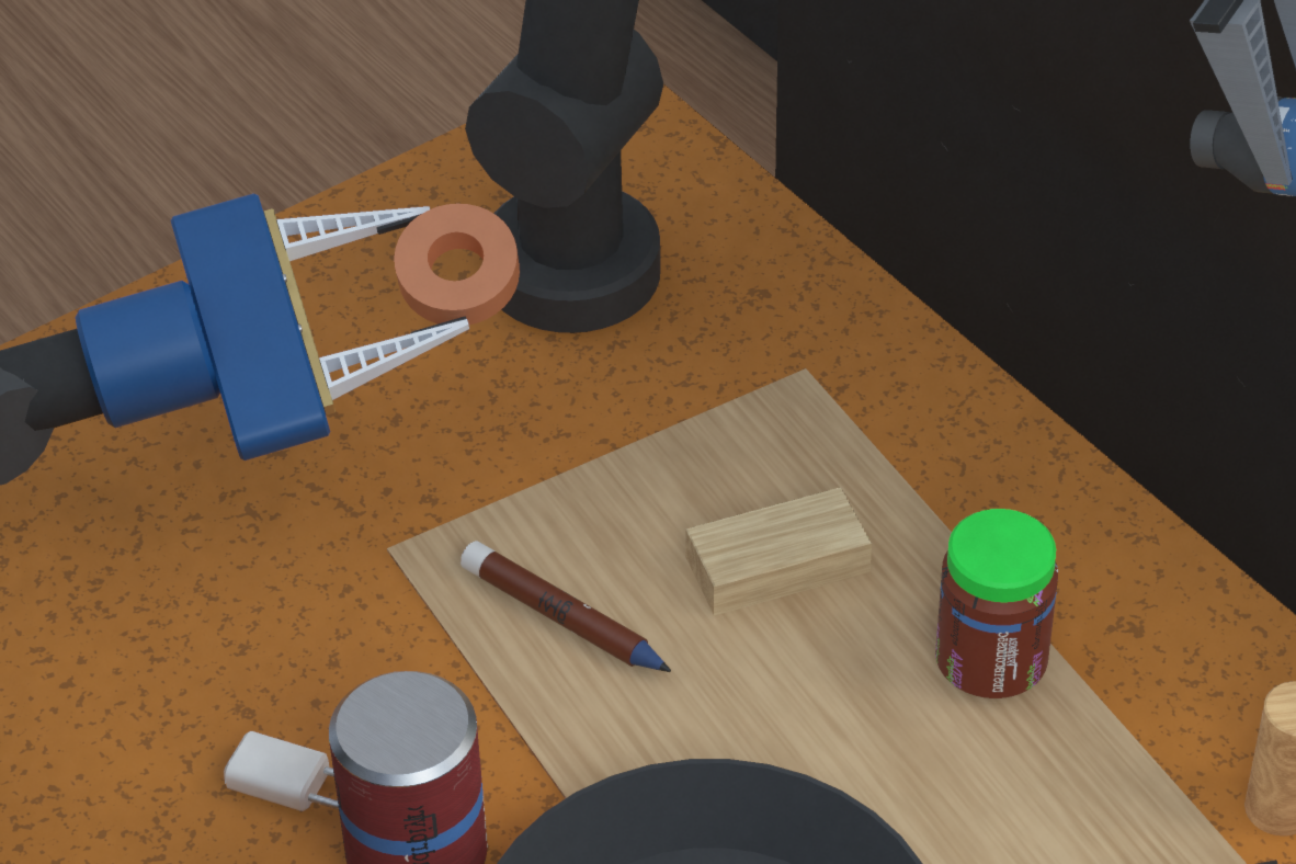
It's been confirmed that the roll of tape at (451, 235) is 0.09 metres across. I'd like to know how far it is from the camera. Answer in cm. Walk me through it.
Physical span ≈ 9.0 cm (your figure)
Endpoints: (395, 264), (518, 264)
Apparent span = 518 - 395 = 123 px
Focal length ≈ 3130 px
Depth = focal length * physical span / apparent span = 3130 * 9.0 / 123 = 229.0 cm
